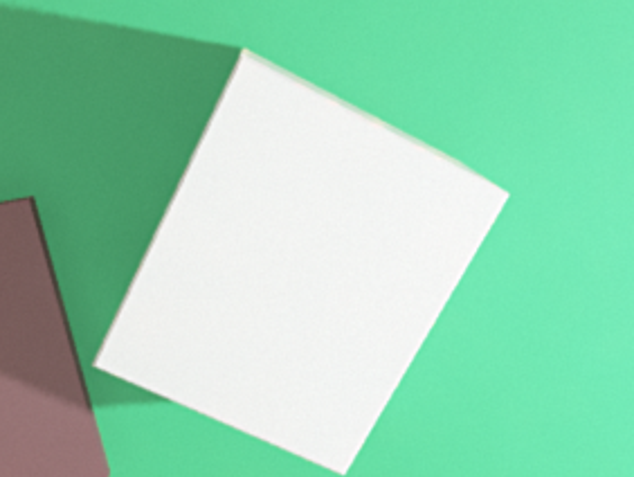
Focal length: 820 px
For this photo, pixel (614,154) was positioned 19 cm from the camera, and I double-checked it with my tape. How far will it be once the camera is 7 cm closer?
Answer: Going by the figure you gave, it's 12 cm.
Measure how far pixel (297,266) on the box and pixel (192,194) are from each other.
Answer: It comes to 2.3 cm.
